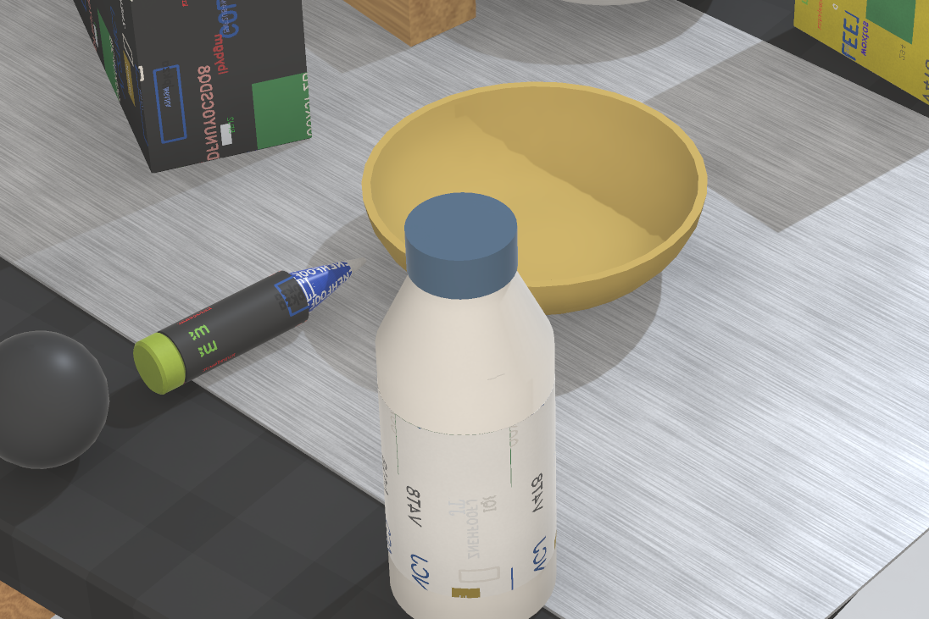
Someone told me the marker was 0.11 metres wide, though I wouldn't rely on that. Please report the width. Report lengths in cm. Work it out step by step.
Depth: about 87.4 cm
Endpoints: (239, 290), (265, 341)
Size in pixels = sqrt((265 - 239)^2 + (341 - 290)^2) = 57 px
Focal length: about 2710 px
Actual size = depth * size in pixels / focal length = 87.4 * 57 / 2710 = 1.8 cm
